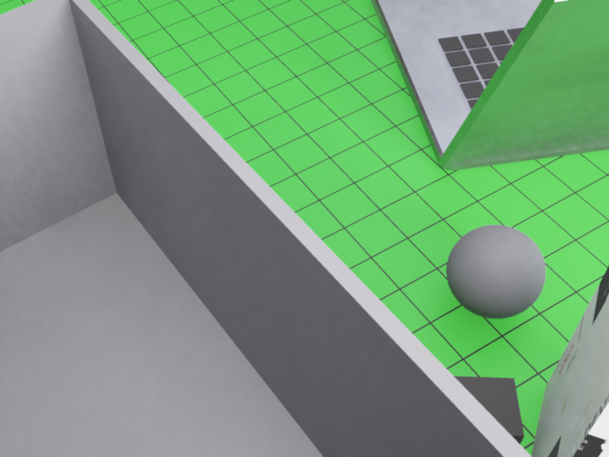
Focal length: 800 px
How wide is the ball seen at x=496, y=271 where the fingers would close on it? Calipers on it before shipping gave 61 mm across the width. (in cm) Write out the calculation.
Real span = 6.1 cm, as given
There's nothing to calculate: the width is 6.1 cm.
